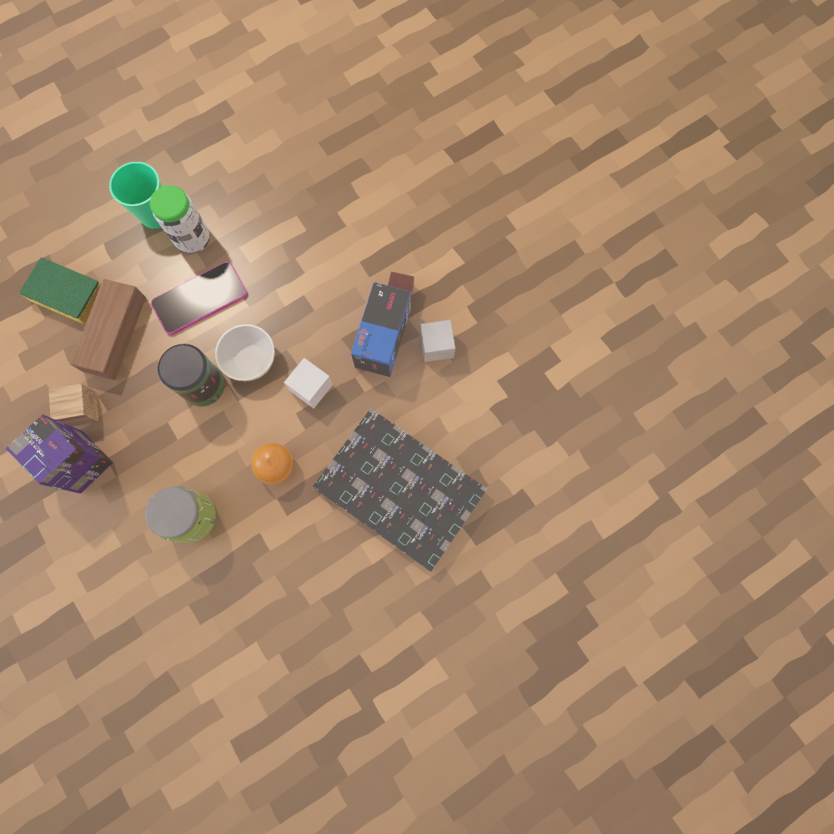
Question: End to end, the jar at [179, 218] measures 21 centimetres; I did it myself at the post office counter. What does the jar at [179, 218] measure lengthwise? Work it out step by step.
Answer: Actual size = 21.0 cm (from the question)
No estimate is needed, so the answer is 21.0 cm.
